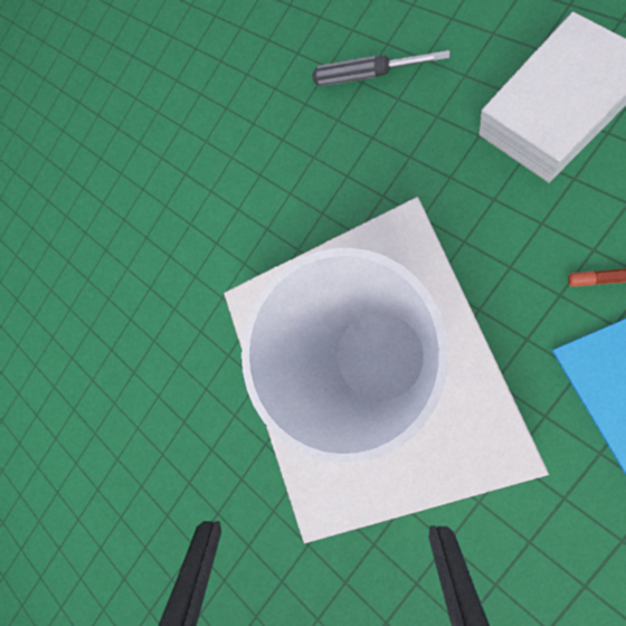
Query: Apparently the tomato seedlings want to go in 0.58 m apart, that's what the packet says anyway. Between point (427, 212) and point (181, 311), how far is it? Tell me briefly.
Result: roughly 0.2 m
